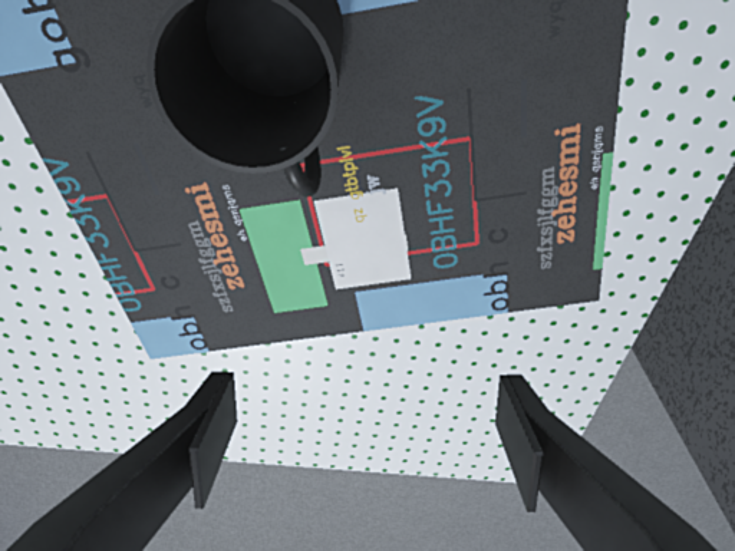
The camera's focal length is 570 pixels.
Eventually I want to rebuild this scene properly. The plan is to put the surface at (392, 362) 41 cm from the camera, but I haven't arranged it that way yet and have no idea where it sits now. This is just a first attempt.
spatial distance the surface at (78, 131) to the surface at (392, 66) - 21.2 cm.
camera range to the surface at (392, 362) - 50.7 cm.
